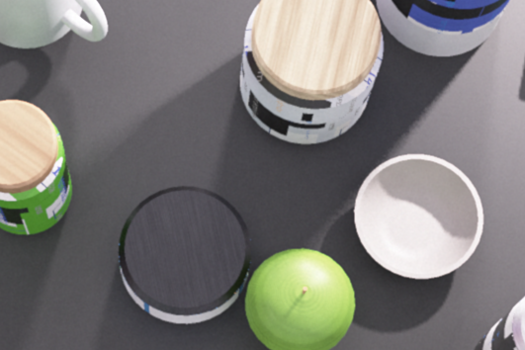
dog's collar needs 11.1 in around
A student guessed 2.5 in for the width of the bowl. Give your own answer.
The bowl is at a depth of 39.5 in.
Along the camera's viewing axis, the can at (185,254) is 37.9 in out.
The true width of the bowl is 3.2 in.
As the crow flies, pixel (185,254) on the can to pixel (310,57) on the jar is 5.8 in.
